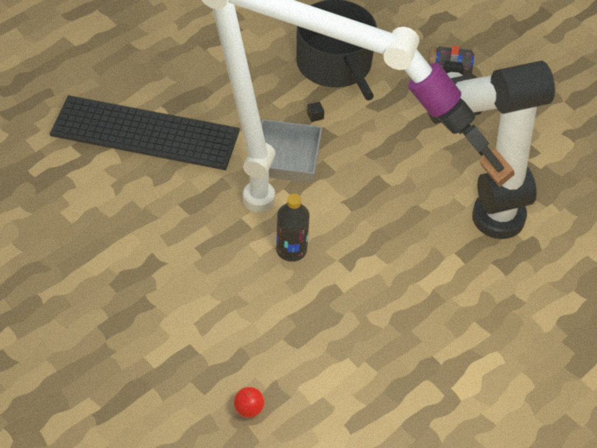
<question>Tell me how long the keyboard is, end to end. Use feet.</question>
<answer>My estimate is 1.4ft.</answer>
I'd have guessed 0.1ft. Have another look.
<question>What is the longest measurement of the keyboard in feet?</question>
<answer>around 1.4ft</answer>
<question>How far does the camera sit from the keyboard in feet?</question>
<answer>8.9ft from the camera.</answer>
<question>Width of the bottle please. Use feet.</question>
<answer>I'd estimate 0.2ft.</answer>
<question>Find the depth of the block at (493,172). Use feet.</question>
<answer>7.4ft.</answer>
